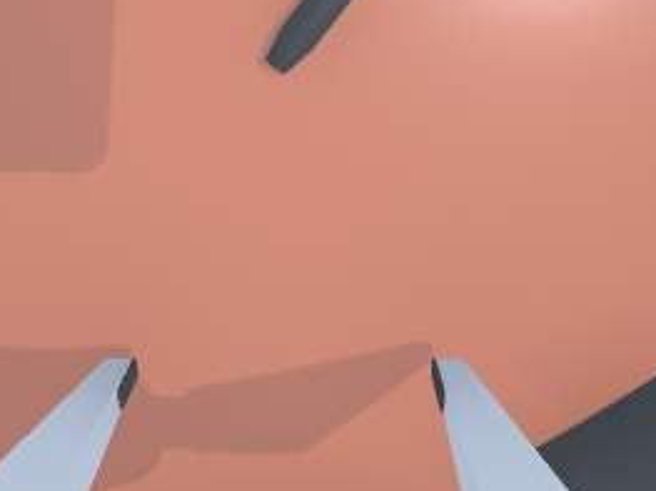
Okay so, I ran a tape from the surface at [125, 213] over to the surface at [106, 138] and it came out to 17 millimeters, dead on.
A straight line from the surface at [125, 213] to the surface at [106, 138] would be 17 millimeters long.
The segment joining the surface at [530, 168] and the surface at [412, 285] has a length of 37 millimeters.
